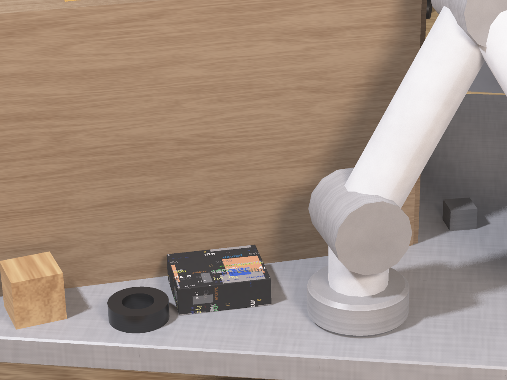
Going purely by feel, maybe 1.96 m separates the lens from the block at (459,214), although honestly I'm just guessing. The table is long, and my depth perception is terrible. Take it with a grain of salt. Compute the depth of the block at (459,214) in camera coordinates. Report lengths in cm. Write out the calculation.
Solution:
Real size ≈ 3.9 cm
Opposite edges: (443, 215), (477, 212)
Apparent size = √((477 − 443)² + (215 − 212)²) = 34 px
Focal length ≈ 1340 px
Depth = focal length × real size / apparent size = 1340 × 3.9 / 34 = 153.7 cm
